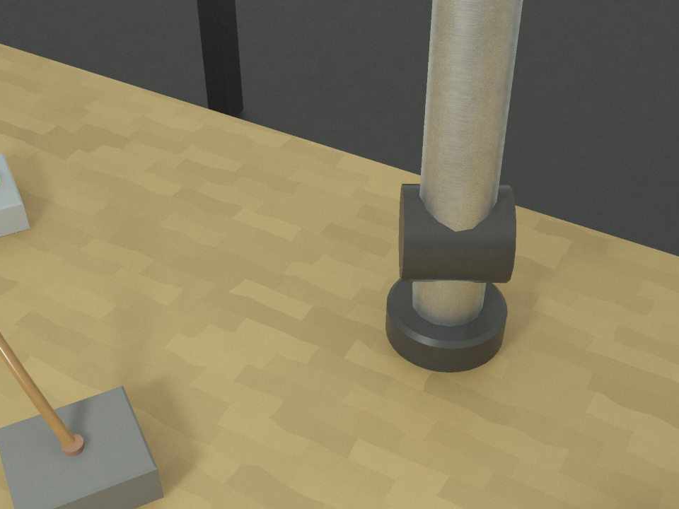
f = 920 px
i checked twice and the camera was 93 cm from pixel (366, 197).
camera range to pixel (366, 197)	93 cm
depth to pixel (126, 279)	84 cm
